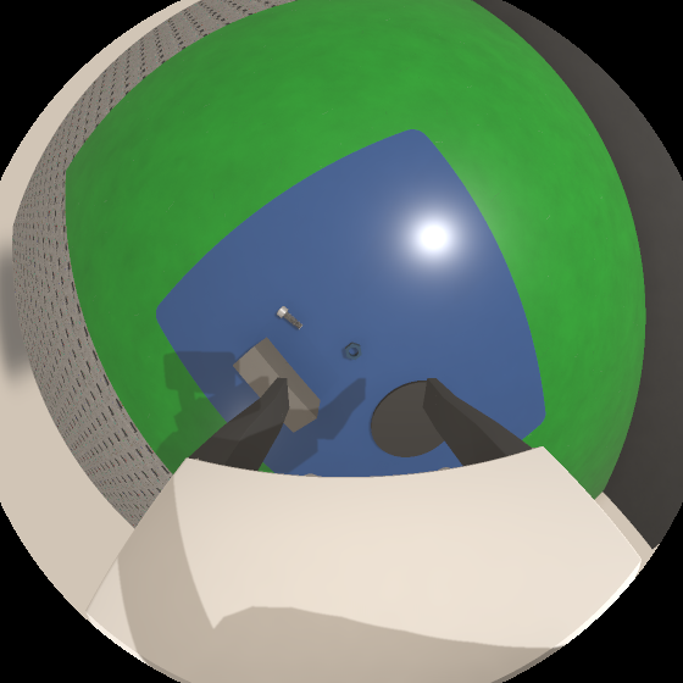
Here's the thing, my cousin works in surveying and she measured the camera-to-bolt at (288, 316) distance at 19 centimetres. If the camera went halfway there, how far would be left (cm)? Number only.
9.5

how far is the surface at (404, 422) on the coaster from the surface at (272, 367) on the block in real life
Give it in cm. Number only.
13.6

